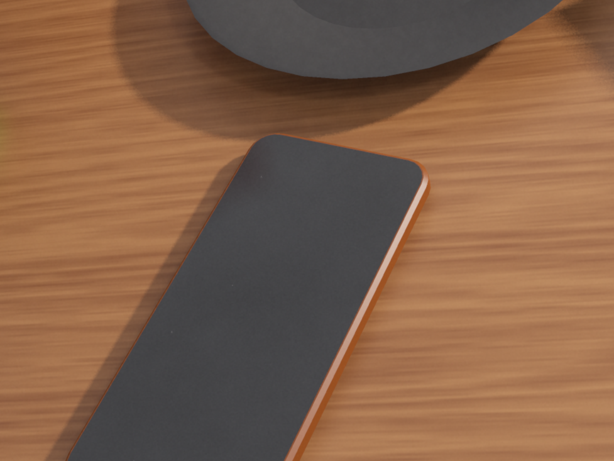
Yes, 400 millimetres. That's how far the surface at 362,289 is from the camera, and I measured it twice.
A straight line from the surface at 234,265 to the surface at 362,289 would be 52 millimetres long.
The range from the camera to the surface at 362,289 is 400 millimetres.
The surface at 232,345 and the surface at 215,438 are 36 millimetres apart.
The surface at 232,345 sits 400 millimetres from the camera.
